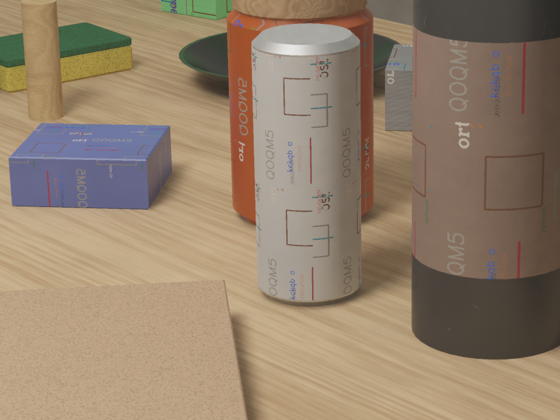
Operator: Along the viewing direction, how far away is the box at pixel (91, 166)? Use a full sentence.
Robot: The box at pixel (91, 166) sits 100.5 centimeters from the camera.
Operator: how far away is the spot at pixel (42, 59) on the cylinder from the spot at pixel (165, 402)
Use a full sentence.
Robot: The distance from the spot at pixel (42, 59) on the cylinder to the spot at pixel (165, 402) is 50.7 centimeters.
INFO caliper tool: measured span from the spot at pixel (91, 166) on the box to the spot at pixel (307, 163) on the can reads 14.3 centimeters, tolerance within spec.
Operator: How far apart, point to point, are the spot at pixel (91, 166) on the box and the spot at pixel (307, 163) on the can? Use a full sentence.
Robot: The direct distance between the spot at pixel (91, 166) on the box and the spot at pixel (307, 163) on the can works out to 14.3 centimeters.
